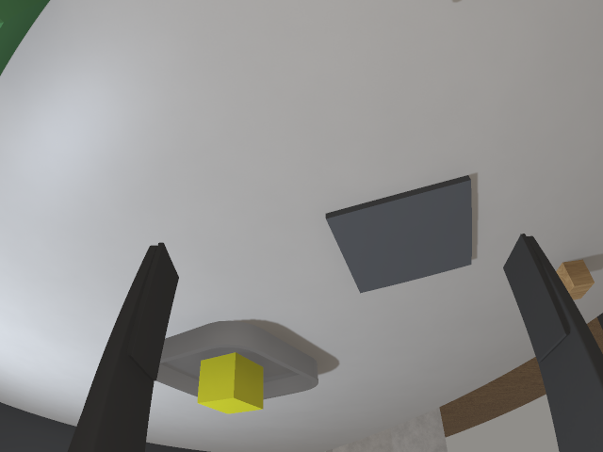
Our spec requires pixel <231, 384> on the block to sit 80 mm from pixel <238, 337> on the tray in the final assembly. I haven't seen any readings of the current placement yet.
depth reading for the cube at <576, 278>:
254 mm
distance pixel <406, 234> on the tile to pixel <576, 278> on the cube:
174 mm
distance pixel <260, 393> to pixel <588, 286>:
331 mm
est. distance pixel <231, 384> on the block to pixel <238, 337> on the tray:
66 mm
